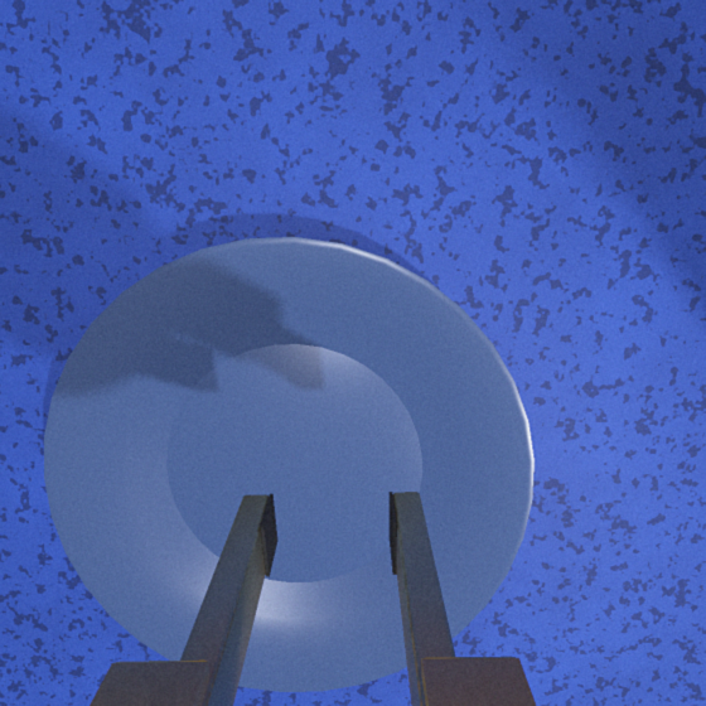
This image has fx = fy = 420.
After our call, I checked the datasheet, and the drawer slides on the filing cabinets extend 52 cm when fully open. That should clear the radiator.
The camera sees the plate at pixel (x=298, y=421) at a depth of 21 cm.
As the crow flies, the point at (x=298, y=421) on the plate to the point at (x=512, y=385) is 10 cm.
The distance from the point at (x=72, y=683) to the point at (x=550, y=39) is 41 cm.
